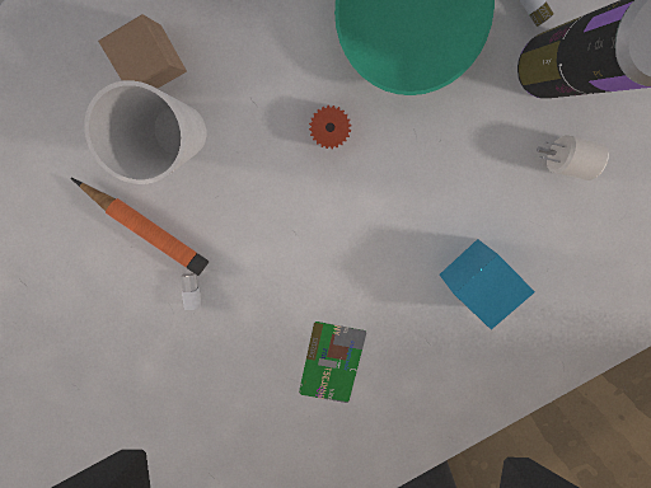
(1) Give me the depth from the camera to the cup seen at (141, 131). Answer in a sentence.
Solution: It's about 34.9 cm away.
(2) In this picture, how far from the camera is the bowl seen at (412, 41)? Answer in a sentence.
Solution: It's roughly 35 cm from the lens.
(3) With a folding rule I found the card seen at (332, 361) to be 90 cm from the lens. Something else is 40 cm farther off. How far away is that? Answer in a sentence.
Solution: That comes to 130 cm.
